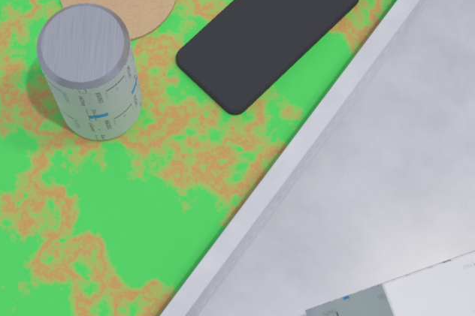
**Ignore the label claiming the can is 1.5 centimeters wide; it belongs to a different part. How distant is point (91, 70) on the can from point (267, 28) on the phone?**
18.9 centimeters

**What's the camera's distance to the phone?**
81.2 centimeters

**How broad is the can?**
6.4 centimeters

